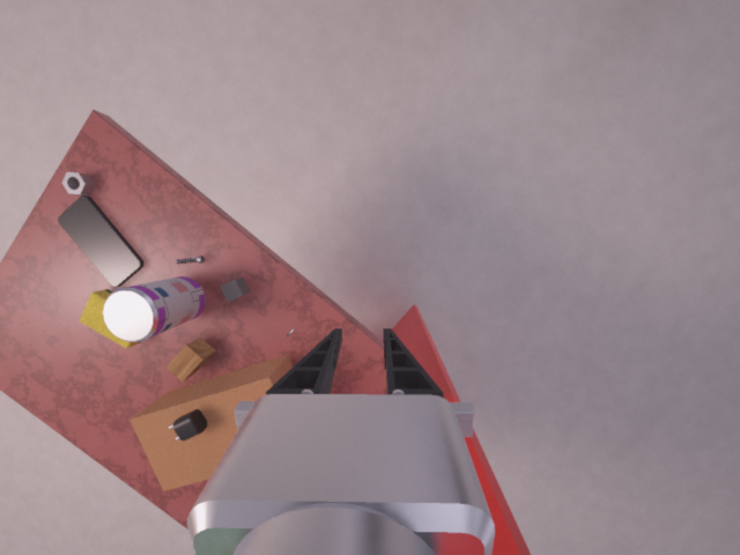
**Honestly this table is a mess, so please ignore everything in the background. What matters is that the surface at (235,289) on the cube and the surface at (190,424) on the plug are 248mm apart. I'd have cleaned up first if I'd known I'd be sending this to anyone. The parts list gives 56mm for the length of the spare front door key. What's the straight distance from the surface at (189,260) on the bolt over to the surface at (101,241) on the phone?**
189mm

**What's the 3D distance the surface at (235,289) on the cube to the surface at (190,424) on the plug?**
248mm

